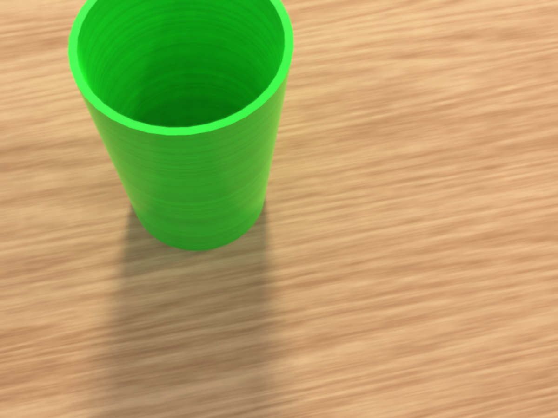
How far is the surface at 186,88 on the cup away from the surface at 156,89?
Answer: 12 millimeters
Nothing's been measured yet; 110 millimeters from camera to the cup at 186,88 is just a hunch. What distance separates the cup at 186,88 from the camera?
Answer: 487 millimeters
